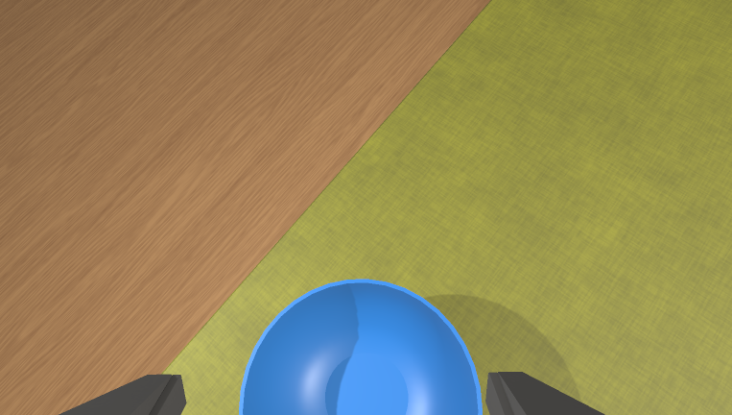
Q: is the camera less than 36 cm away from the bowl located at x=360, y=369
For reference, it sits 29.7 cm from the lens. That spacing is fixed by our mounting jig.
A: yes
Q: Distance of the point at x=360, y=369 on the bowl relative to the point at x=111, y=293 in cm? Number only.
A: 95.8
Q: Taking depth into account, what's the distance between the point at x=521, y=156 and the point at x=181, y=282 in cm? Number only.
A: 90.8
